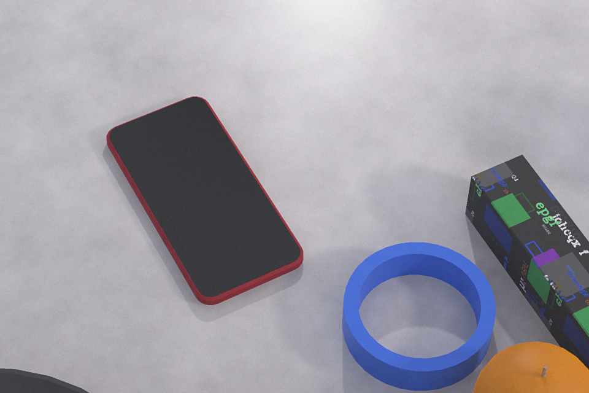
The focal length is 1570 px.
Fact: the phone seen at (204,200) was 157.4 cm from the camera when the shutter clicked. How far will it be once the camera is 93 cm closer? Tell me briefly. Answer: Going by the figure you gave, it's 64.4 cm.
